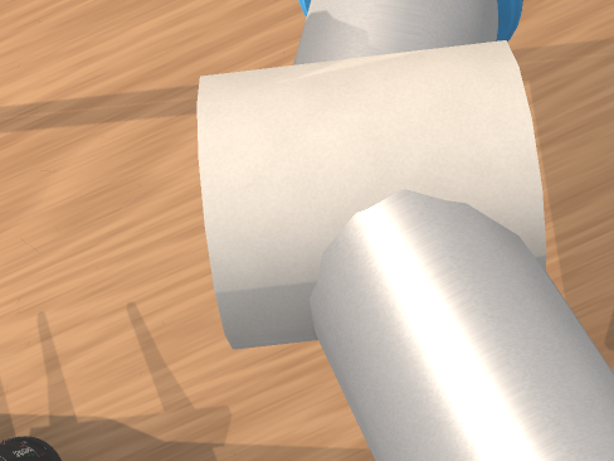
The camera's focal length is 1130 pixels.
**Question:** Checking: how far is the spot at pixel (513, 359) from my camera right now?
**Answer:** around 23.7 cm

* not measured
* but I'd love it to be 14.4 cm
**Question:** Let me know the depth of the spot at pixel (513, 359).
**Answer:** around 23.7 cm

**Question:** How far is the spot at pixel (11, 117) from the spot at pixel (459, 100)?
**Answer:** around 59 cm

